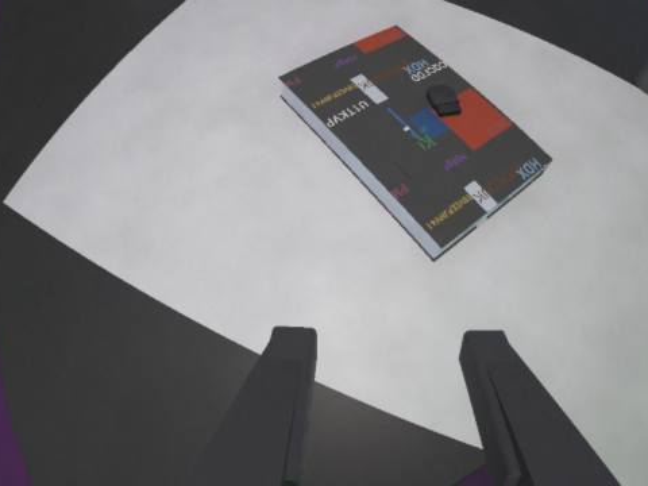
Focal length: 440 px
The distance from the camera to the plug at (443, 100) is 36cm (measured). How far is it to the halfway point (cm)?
18cm
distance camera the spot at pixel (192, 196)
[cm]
36cm
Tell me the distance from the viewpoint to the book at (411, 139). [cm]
35cm
